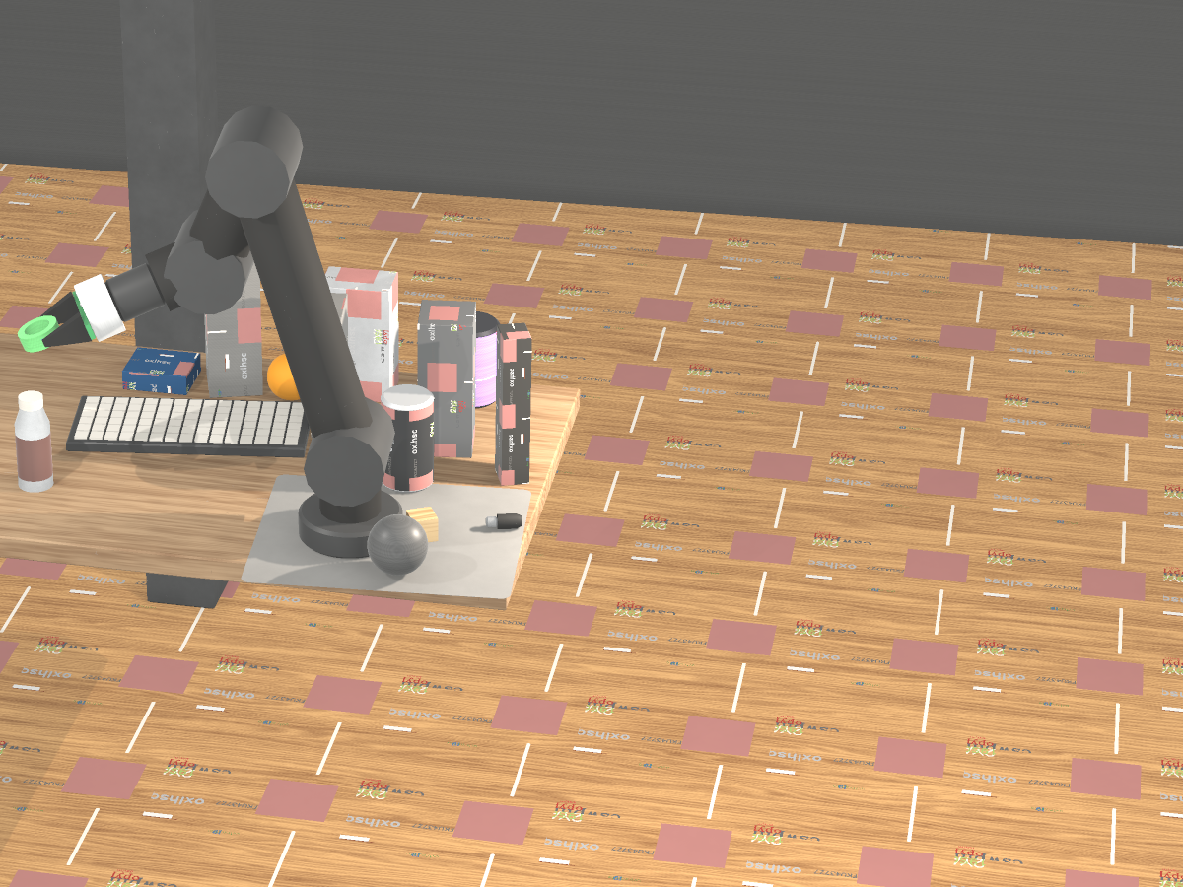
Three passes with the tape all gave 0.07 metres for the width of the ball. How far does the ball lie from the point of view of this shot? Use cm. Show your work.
Physical size = 7.0 cm (your figure)
Edges: (368, 545), (427, 545)
Size in the image = 427 - 368 = 59 px
Focal length ≈ 3240 px
Depth = focal length · physical size / size in the image = 3240 · 7.0 / 59 = 384.4 cm
